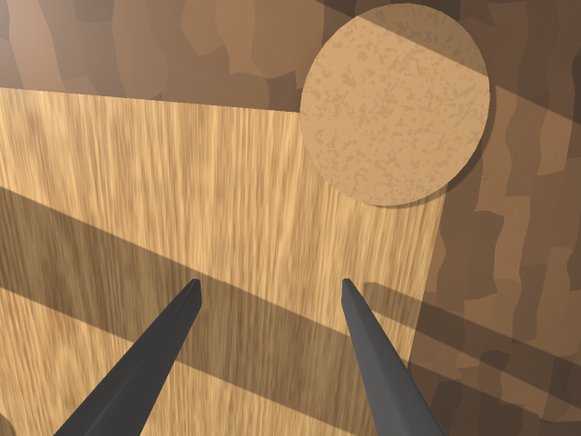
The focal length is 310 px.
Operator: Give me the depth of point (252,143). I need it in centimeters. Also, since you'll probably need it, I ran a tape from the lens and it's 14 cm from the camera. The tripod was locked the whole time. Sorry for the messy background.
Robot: 14 cm
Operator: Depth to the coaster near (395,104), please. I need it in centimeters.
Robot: approximately 13 cm
